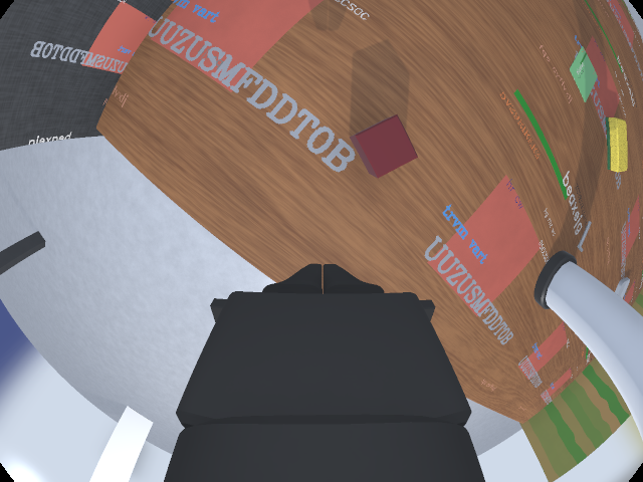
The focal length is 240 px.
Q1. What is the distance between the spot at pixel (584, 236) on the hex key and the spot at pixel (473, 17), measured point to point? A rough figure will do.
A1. They're about 34cm apart.

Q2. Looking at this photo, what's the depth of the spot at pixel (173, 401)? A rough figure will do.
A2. About 136cm.

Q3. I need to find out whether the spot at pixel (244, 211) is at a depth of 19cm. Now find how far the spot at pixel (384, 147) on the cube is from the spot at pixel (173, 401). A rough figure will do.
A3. roughly 215cm

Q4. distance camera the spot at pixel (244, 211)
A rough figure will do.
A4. It's about 21cm away.

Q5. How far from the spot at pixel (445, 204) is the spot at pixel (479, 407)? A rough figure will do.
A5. approx 234cm

